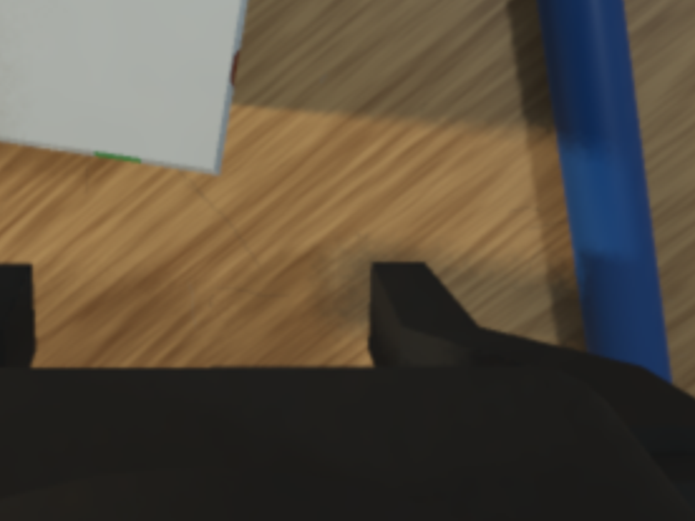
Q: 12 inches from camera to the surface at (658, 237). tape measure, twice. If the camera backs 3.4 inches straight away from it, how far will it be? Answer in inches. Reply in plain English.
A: That comes to 15.4 inches.
